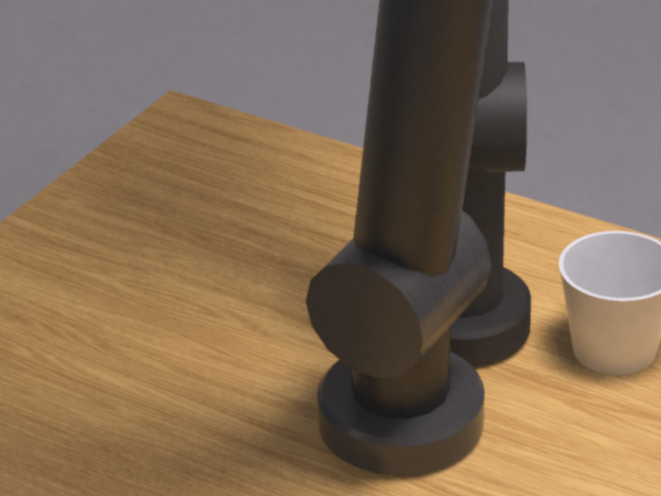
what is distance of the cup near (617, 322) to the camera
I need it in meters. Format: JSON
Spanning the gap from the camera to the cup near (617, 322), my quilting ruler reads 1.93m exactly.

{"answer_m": 1.93}

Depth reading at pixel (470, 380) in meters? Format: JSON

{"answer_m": 1.91}

